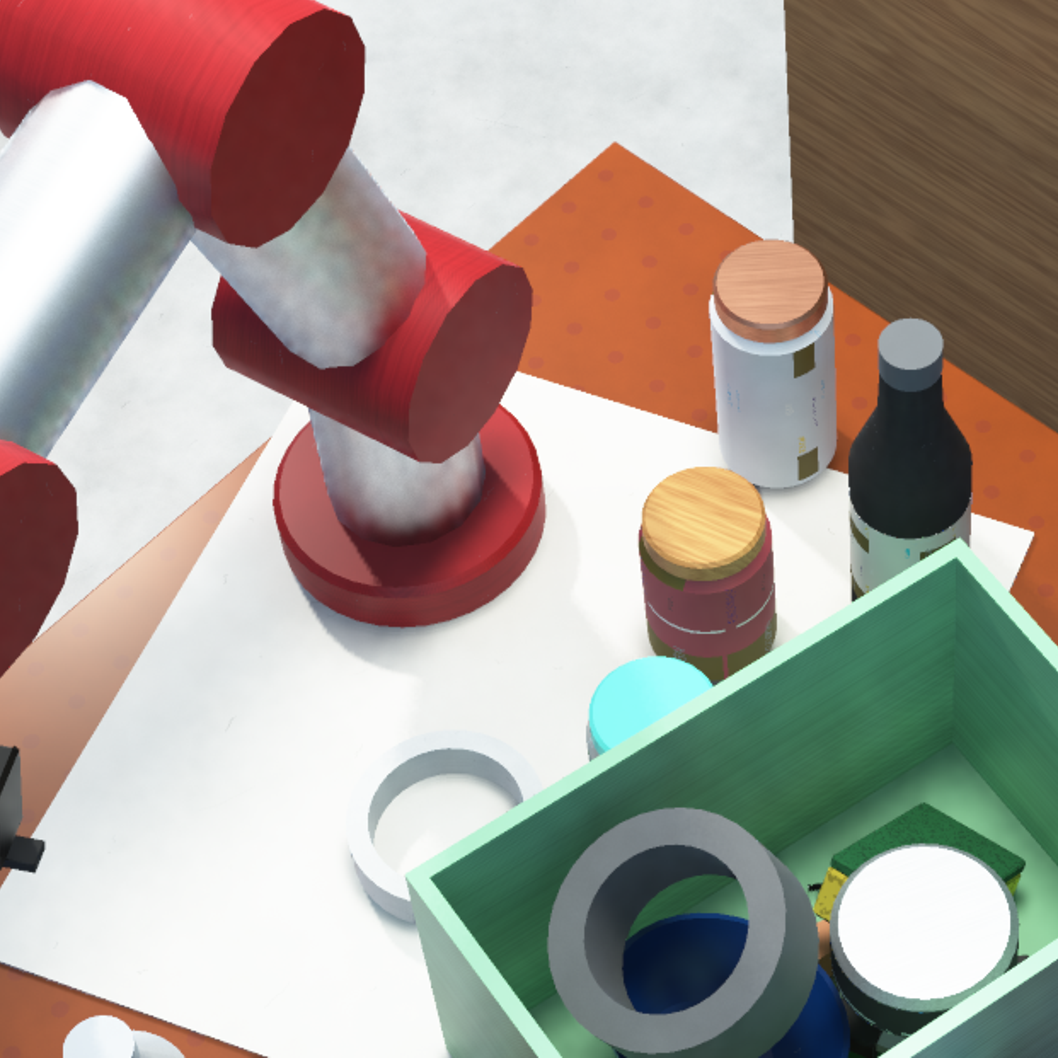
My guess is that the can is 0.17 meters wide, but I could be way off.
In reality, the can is 0.09 meters wide.
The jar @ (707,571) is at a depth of 1.69 meters.
